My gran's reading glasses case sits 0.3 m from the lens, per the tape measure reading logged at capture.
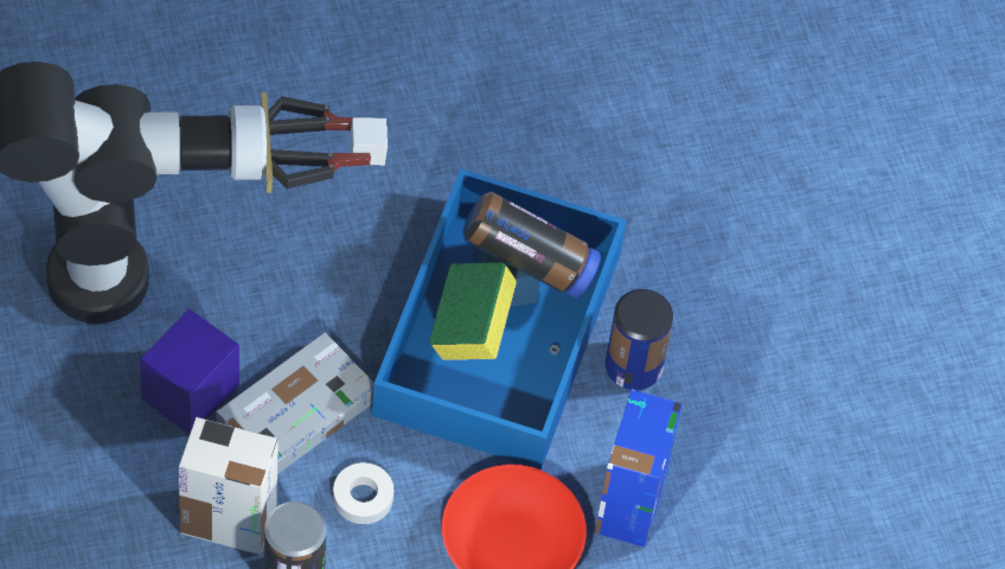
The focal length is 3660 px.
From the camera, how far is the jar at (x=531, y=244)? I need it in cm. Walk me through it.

Physical size ≈ 6.2 cm
Edges: (518, 269), (544, 220)
Apparent size = √((544 − 518)² + (269 − 220)²) = 55 px
Depth = focal length × physical size / apparent size = 3660 × 6.2 / 55 = 412.6 cm
